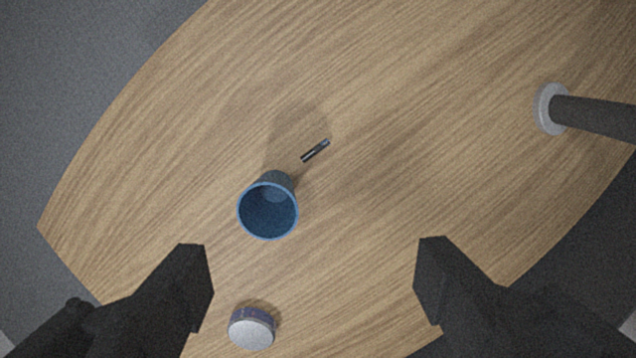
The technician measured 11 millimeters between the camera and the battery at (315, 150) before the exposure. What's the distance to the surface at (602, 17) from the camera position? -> around 331 millimeters
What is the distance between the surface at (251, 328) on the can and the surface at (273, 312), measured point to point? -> around 50 millimeters
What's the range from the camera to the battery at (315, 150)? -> Roughly 385 millimeters. The 11 millimeters figure must have the wrong number or unit.
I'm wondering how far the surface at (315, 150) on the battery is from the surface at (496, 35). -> around 326 millimeters
